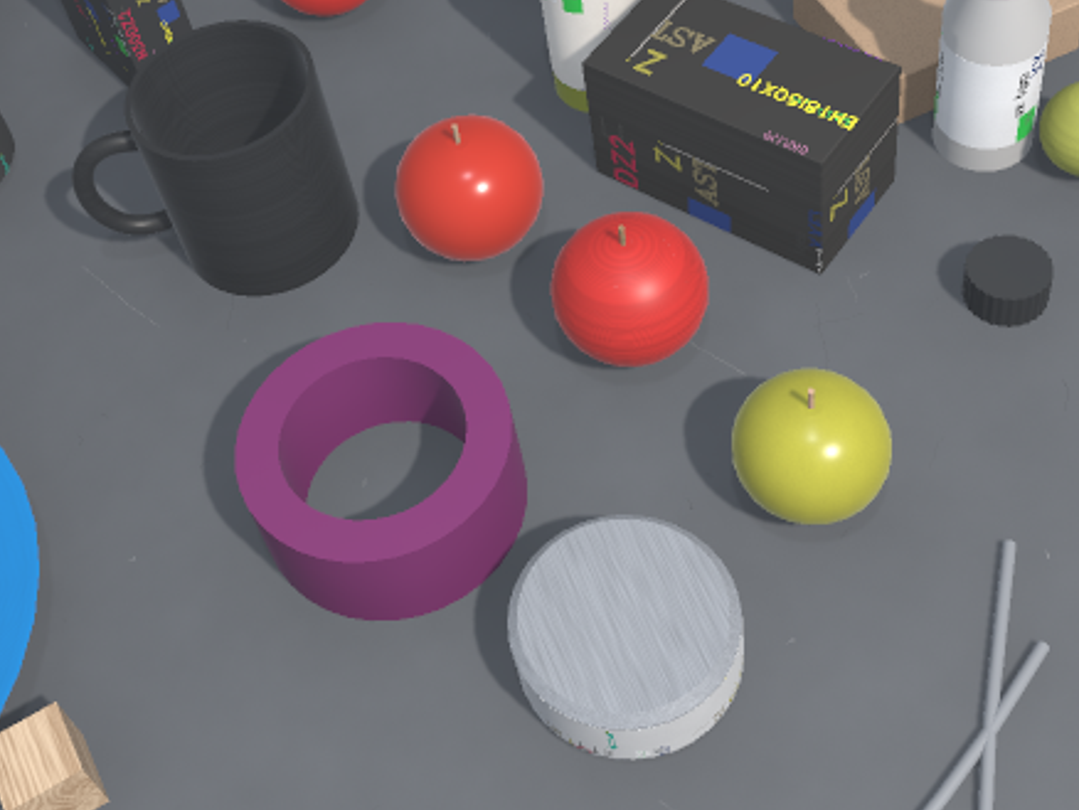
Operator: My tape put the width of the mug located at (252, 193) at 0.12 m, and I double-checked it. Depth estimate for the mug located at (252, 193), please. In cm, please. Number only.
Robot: 68.8
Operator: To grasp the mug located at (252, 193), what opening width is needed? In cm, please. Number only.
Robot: 12
